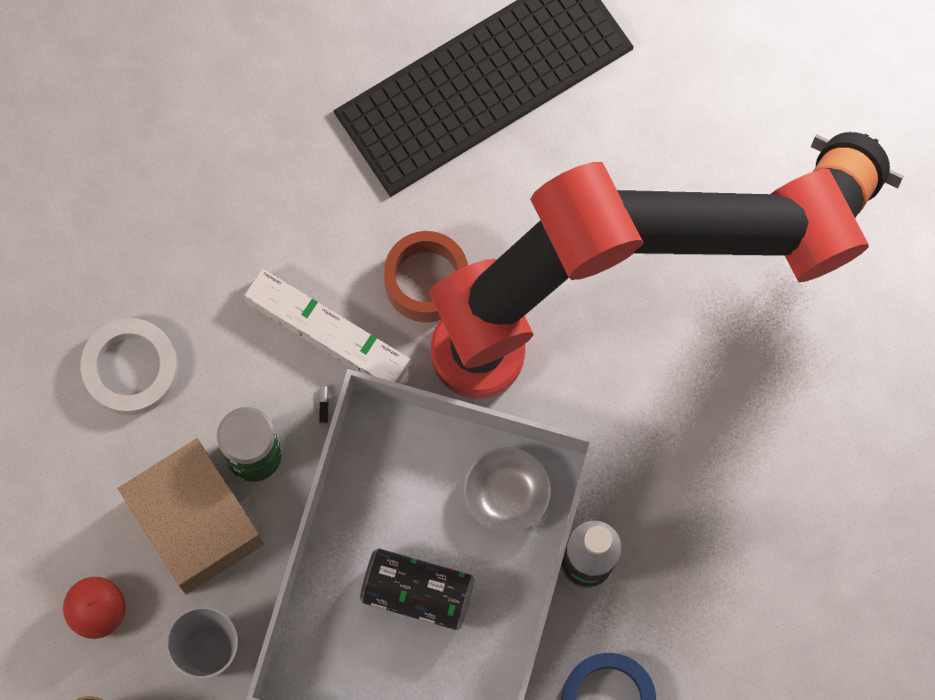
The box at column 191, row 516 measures 0.4 feet across.
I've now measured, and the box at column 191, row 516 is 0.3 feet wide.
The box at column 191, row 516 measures 0.3 feet across.
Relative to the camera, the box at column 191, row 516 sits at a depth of 7 feet.
